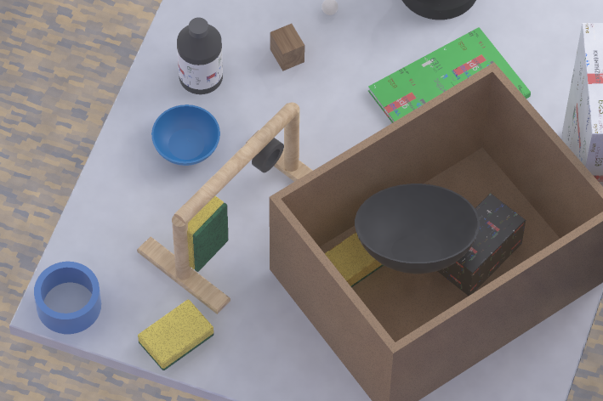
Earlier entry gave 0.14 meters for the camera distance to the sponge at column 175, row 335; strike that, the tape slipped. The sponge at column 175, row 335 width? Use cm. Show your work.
Distance from the camera ≈ 372.7 cm
Endpoints: (163, 317), (188, 352)
Size in pixels = √((188 - 163)² + (352 - 317)²) = 43 px
Focal length ≈ 2550 px
Physical size = distance from the camera × size in pixels / focal length = 372.7 × 43 / 2550 = 6.3 cm
